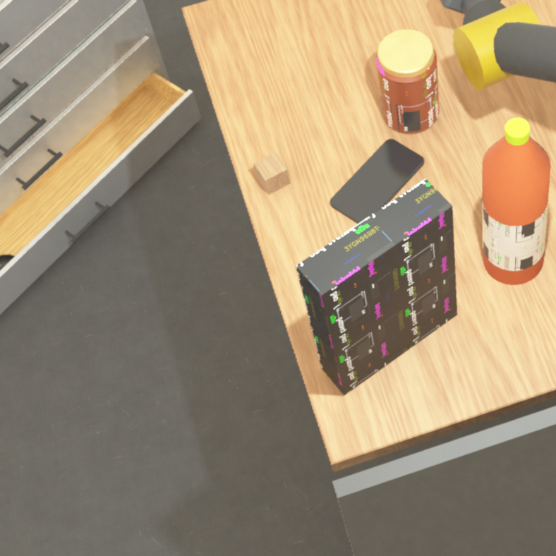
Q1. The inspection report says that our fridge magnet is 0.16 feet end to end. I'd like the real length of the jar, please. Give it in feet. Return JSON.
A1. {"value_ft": 0.5}

